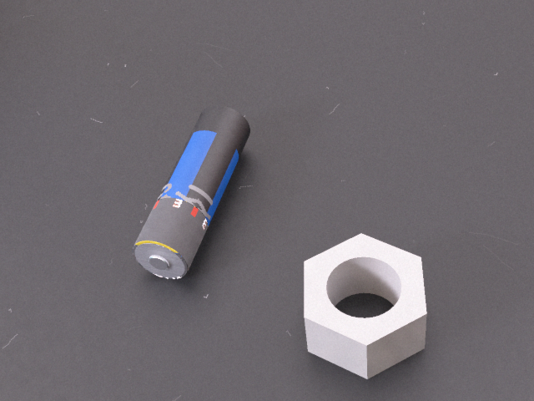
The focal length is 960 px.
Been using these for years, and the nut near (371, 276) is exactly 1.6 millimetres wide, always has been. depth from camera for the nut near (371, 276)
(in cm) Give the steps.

1.6 millimetres can't be right, so I'll go by the picture.
Physical size: about 3.8 cm
Edges: (304, 306), (425, 306)
Apparent size = 425 - 304 = 121 px
Distance from the camera = focal length * physical size / apparent size = 960 * 3.8 / 121 = 30.1 cm
